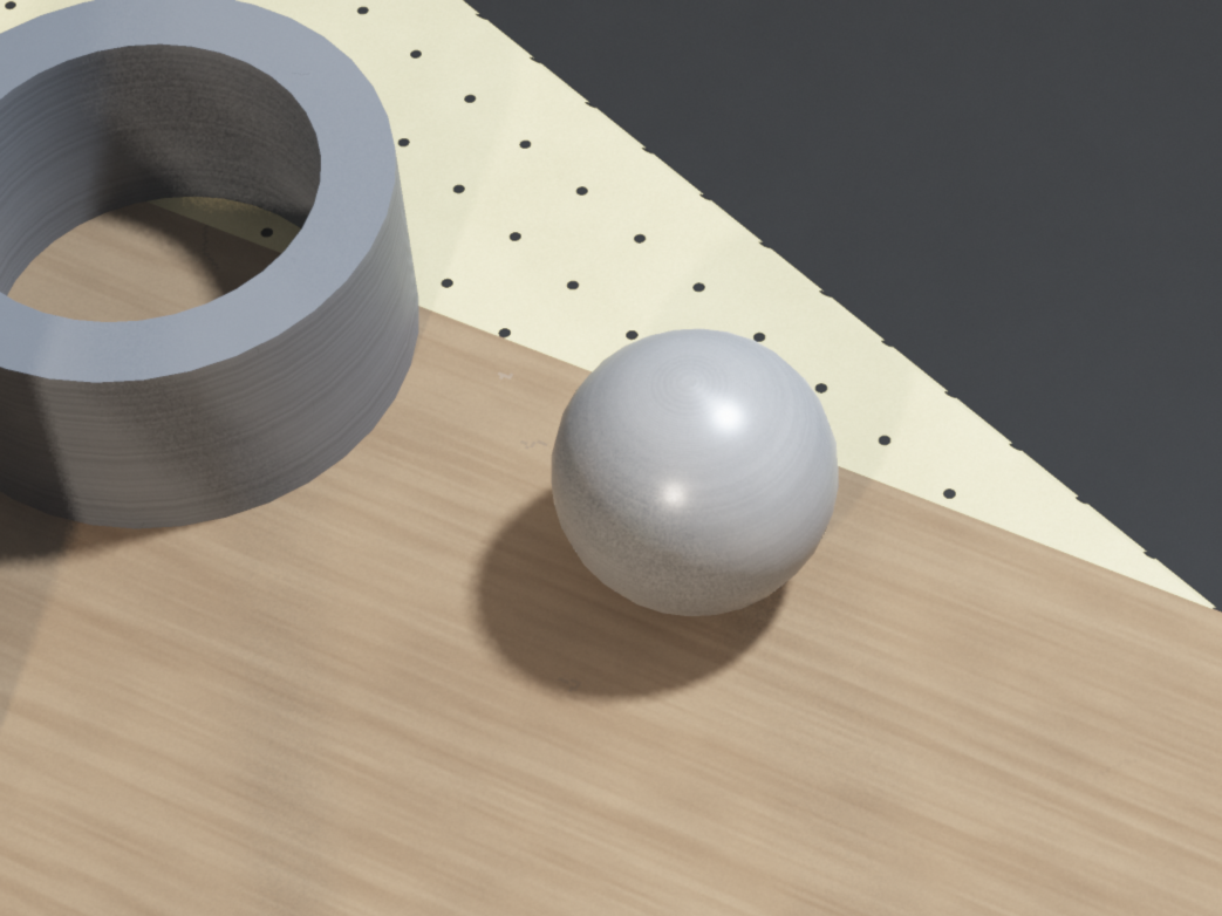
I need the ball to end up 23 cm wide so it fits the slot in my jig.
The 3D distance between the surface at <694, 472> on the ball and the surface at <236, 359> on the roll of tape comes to 9.6 cm.
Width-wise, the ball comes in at 5.6 cm.
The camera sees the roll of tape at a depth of 69.5 cm.
